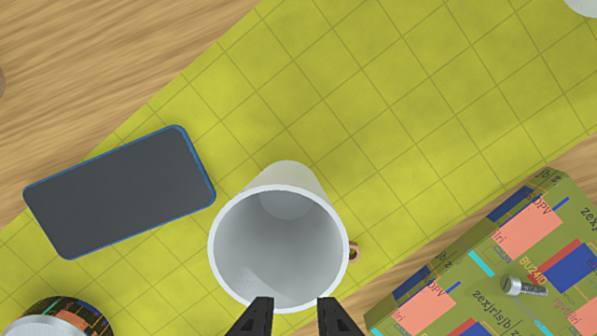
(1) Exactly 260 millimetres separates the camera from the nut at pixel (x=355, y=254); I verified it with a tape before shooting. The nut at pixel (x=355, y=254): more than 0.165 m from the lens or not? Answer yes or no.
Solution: Yes
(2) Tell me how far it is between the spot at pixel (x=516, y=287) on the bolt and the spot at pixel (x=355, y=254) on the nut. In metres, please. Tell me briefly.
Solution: Straight line: 0.109 m.
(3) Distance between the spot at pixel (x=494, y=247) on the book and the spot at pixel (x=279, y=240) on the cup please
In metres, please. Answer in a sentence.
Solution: I get 0.151 m.
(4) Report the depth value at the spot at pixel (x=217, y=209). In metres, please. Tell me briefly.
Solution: Depth: 0.258 m.
